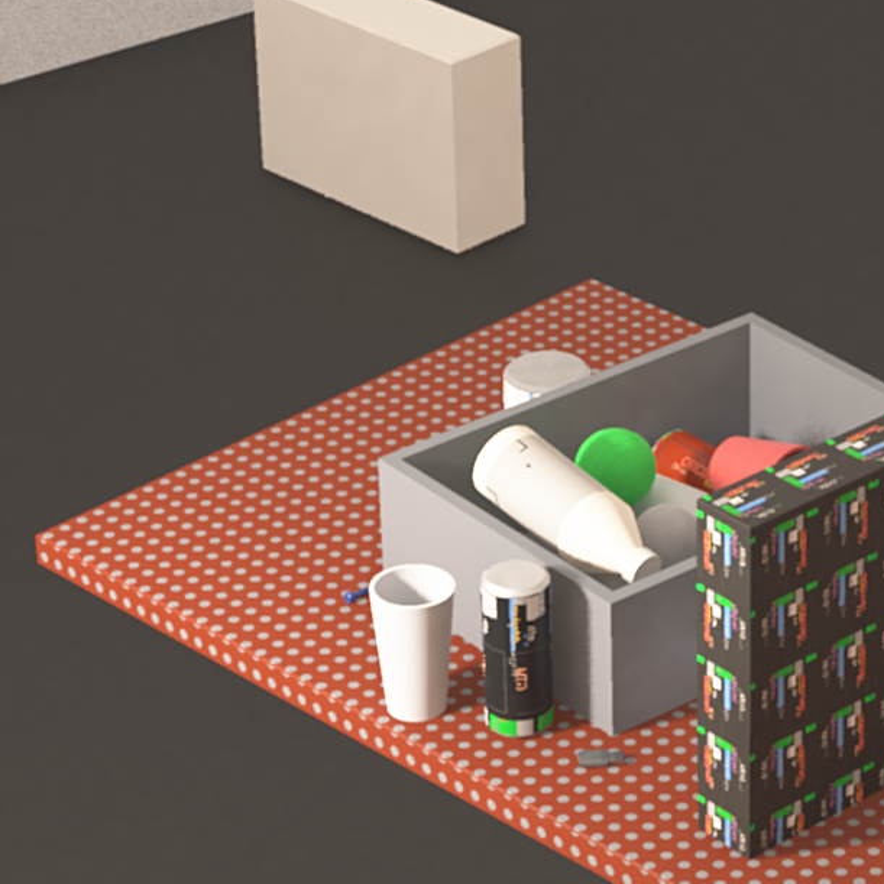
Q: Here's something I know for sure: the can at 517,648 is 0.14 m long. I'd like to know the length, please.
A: 0.14 m
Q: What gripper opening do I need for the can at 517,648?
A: 0.05 m
